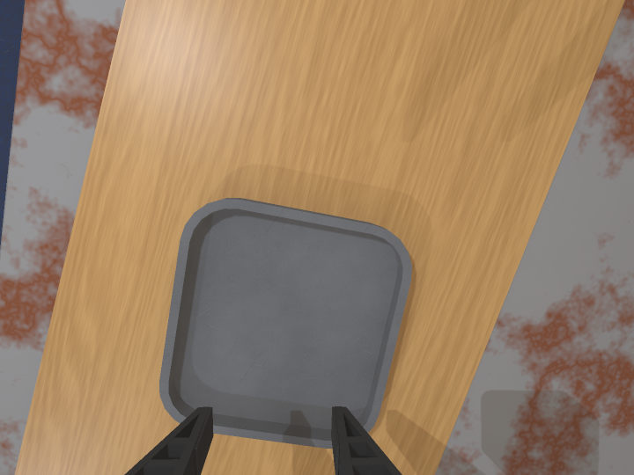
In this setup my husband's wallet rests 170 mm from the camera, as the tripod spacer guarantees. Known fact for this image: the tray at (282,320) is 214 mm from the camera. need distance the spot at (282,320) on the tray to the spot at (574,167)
189 mm.

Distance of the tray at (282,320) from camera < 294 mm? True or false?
True.

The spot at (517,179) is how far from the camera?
213 mm.

